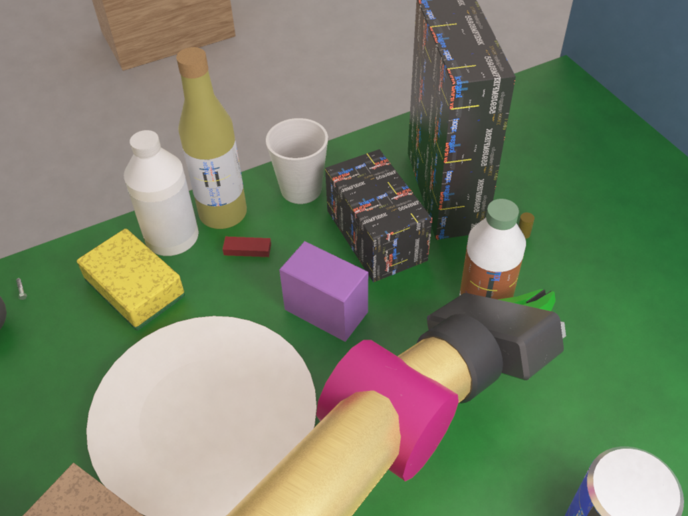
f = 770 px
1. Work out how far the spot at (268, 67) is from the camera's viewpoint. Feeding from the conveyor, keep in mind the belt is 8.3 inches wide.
roughly 86.3 inches
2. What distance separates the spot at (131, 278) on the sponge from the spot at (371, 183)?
roughly 11.3 inches
